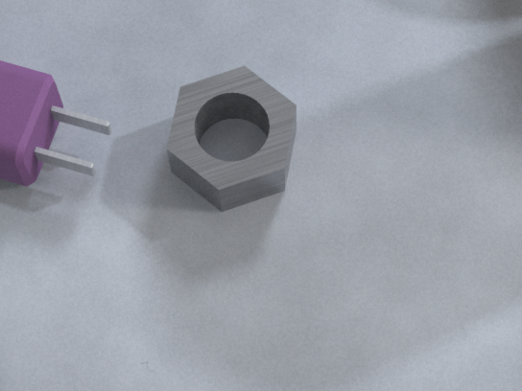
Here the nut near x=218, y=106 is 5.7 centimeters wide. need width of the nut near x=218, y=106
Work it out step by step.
Real size = 5.7 cm, as given
So the width is 5.7 cm.
